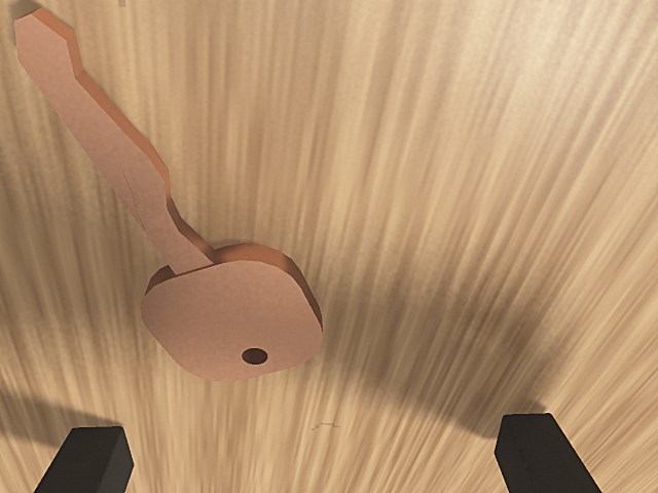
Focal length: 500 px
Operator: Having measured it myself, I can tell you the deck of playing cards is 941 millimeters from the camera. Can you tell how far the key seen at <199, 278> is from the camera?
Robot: The depth is 66 millimeters.
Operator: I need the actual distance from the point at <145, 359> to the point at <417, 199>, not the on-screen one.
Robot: Close to 51 millimeters.
